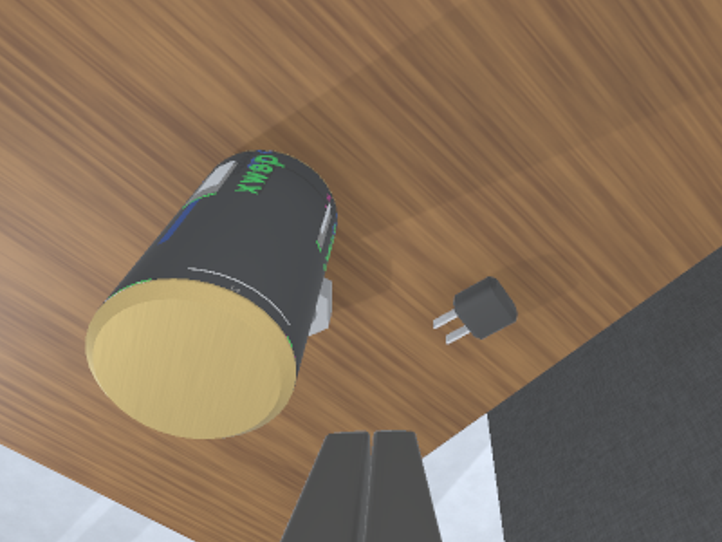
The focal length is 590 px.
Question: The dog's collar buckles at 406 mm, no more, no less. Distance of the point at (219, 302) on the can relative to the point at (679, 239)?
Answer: approximately 235 mm

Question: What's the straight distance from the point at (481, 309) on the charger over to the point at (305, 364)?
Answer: approximately 111 mm

